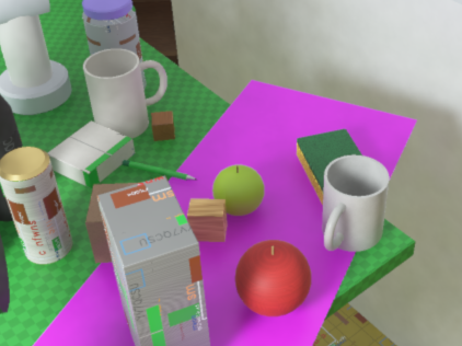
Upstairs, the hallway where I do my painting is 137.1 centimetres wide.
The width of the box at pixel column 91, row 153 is 8.9 centimetres.
